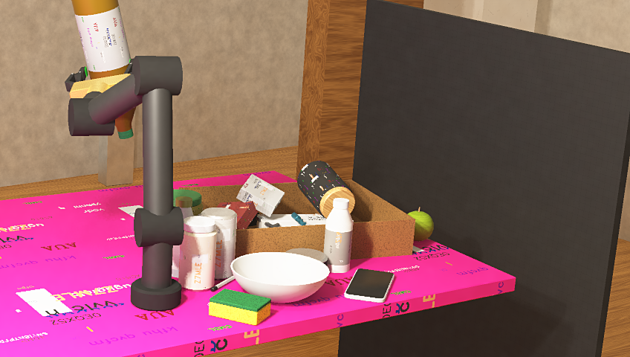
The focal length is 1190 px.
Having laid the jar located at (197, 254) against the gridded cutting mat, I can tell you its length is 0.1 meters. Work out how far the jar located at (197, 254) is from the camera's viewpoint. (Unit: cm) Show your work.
True size = 10.0 cm (from the question)
Opposite edges: (195, 291), (199, 217)
Apparent size = √((199 − 195)² + (291 − 217)²) = 74 px
Distance from the camera = focal length × true size / apparent size = 1190 × 10.0 / 74 = 160.8 cm
